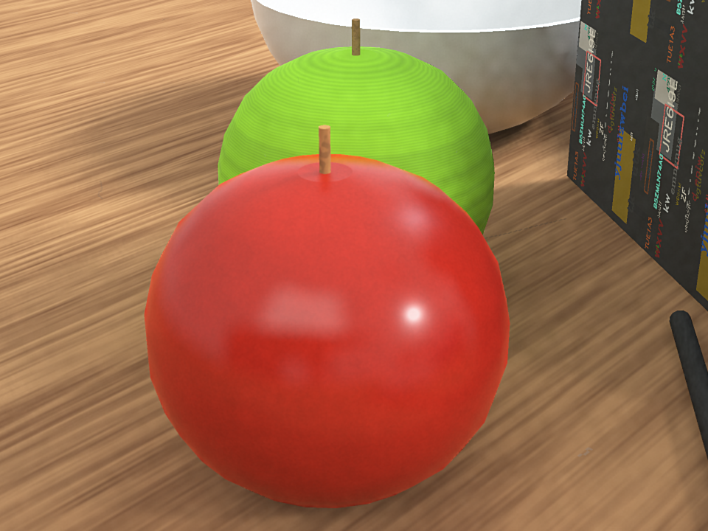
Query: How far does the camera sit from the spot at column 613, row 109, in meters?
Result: 0.408
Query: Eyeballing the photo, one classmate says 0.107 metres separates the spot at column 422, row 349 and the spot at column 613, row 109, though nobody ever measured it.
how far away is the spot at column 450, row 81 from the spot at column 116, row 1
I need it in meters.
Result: 0.441
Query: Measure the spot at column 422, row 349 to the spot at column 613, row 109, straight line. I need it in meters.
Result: 0.204
